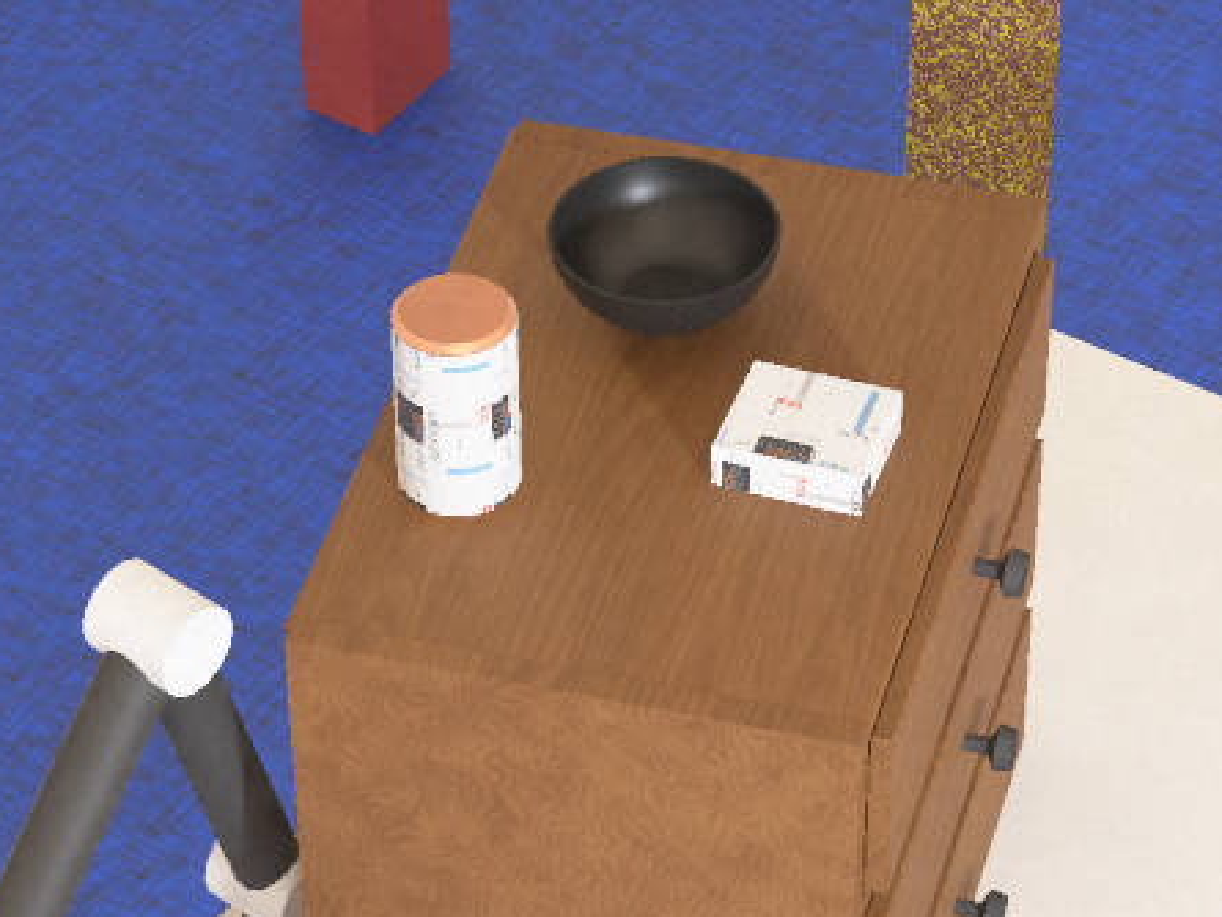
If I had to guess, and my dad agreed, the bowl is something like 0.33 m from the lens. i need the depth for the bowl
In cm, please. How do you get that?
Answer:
Actual span ≈ 12.6 cm
Edges: (550, 247), (778, 247)
Span in the image = 778 − 550 = 228 px
Focal length ≈ 5260 px
Depth = focal length × actual span / span in the image = 5260 × 12.6 / 228 = 290.7 cm
